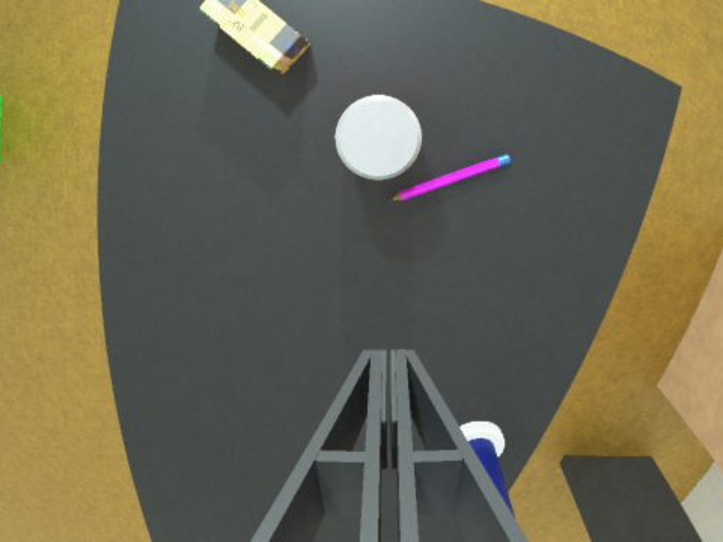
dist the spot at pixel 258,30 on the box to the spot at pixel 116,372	55cm
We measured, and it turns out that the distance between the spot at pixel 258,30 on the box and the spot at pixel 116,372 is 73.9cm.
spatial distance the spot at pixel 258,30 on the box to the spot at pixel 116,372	73.9cm
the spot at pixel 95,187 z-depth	167.8cm
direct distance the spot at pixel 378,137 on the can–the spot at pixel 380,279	28.1cm
